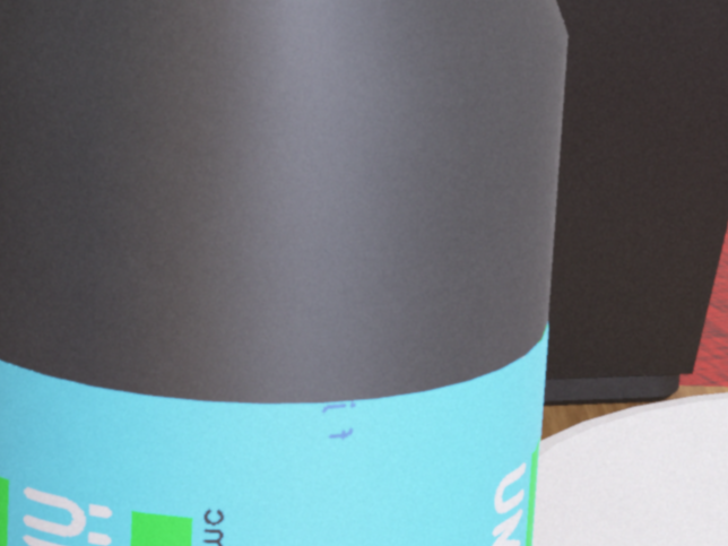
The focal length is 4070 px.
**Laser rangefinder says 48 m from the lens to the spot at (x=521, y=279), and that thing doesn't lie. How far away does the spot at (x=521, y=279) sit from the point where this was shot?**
I think there's been a mix-up: it looks like 48 cm, not 48 m.

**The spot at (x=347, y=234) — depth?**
Approx. 46 cm

